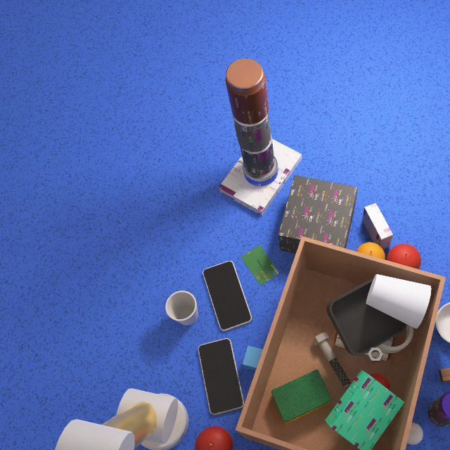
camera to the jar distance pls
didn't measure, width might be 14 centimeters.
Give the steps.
Physical size ≈ 7.2 cm
Edge pixels: (228, 95), (266, 87)
Size in the image = √((266 − 228)² + (95 − 87)²) = 39 px
Focal length ≈ 600 px
Distance from the camera = focal length × physical size / size in the image = 600 × 7.2 / 39 = 110.8 cm
